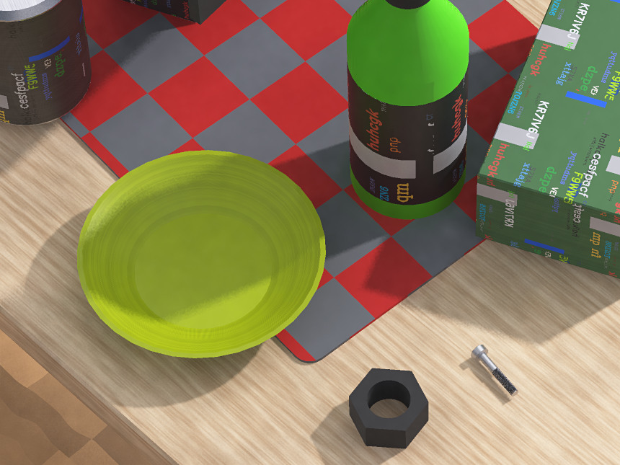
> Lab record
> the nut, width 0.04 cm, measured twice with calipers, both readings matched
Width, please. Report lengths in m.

Roughly 0.04 metres. The 0.04 cm figure must have the wrong number or unit.

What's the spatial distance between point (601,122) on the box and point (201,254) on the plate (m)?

Approx. 0.24 metres.

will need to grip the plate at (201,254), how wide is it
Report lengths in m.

Approx. 0.14 metres.

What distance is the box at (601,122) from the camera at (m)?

Approx. 1.76 metres.

